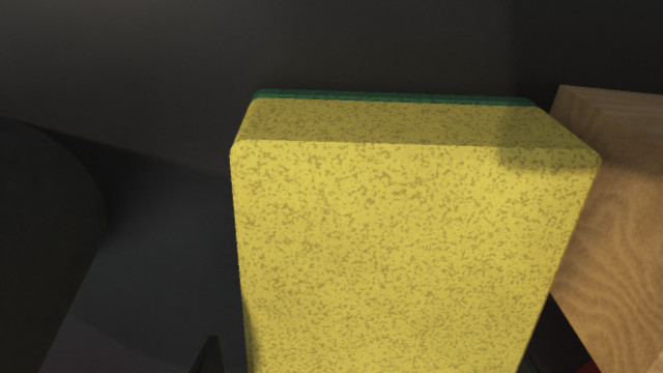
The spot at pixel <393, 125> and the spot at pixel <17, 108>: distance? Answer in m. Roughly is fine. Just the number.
0.09
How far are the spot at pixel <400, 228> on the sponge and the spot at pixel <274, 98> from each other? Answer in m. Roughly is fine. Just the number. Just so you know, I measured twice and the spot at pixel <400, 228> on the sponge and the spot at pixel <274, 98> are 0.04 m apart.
0.04
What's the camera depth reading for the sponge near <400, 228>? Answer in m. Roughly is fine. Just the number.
0.08
